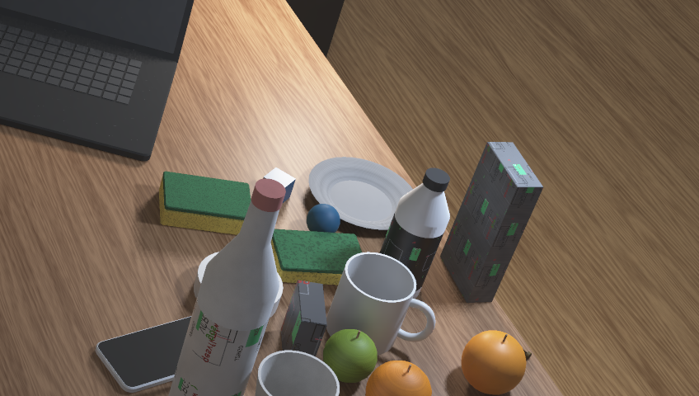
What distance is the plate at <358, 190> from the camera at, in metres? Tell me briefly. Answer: The camera sees the plate at <358, 190> at a depth of 1.95 metres.
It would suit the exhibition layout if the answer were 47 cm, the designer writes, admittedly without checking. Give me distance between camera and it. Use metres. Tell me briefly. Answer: Seen from the camera, the plate at <358, 190> lies at a depth of 1.95 metres.
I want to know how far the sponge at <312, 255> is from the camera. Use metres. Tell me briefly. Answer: The sponge at <312, 255> has a depth from the camera of 1.78 metres.
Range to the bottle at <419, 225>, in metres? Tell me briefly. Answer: Measured from the camera, the bottle at <419, 225> is 1.73 metres away.
